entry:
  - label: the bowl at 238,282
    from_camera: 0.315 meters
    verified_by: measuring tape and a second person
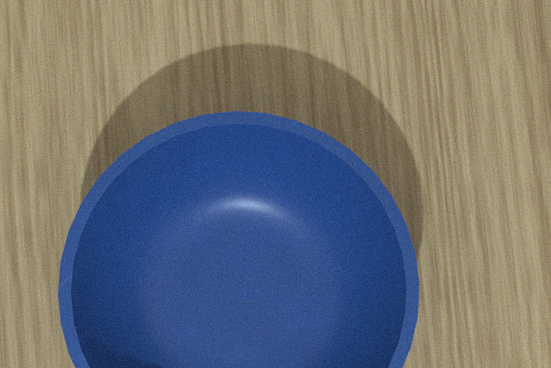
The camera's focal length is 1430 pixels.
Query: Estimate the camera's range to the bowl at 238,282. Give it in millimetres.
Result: 315
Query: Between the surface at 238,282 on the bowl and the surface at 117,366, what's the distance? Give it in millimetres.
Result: 33
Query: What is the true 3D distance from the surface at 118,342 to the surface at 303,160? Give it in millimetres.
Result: 55
